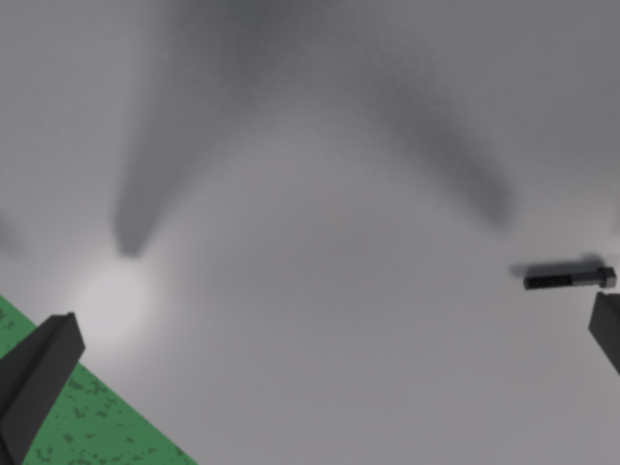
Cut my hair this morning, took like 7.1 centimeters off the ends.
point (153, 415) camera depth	14 centimeters.
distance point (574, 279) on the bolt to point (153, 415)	10.7 centimeters.
